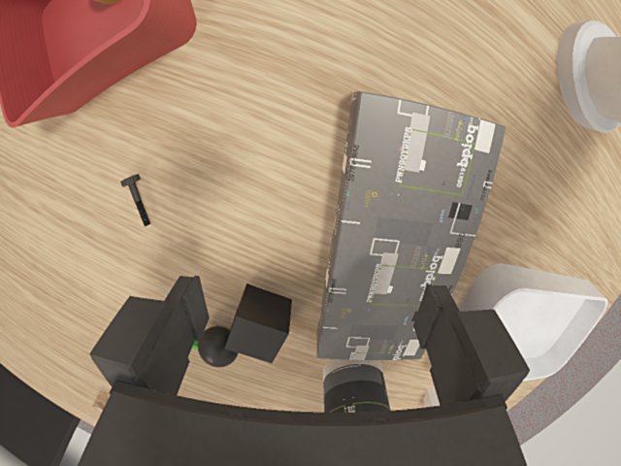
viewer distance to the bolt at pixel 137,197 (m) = 0.173
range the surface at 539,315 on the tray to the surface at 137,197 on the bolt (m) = 0.382
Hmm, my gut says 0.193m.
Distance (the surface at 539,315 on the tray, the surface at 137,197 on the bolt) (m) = 0.382
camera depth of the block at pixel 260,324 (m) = 0.184
